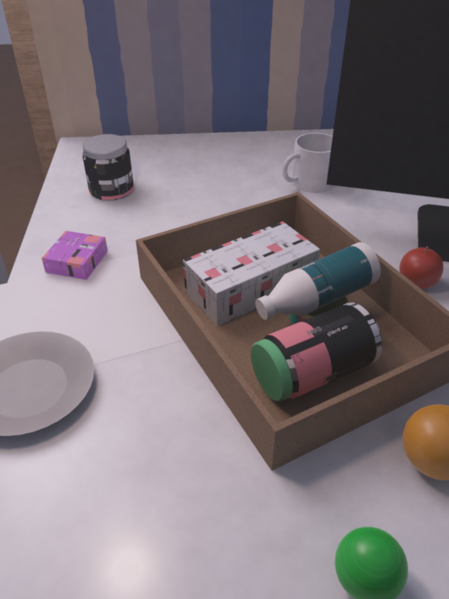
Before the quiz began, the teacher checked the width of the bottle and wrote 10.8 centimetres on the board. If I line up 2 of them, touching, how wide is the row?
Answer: 21.6 centimetres
